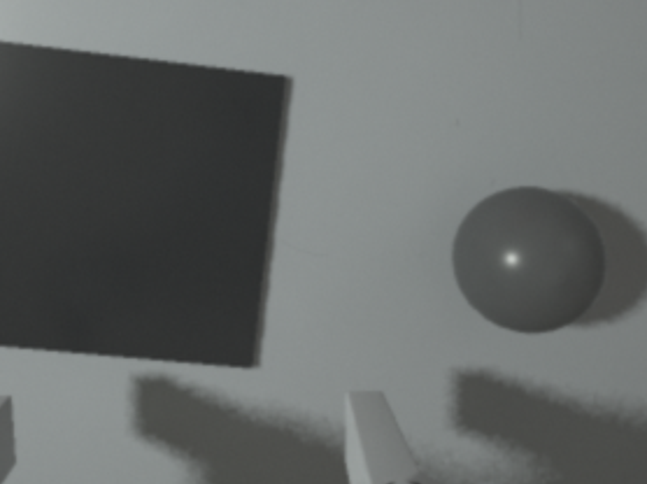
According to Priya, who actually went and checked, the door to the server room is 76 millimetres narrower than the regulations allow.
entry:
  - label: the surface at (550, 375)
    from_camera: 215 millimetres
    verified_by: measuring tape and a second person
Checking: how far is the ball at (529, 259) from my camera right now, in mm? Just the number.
165
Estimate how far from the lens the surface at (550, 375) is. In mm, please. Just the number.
215
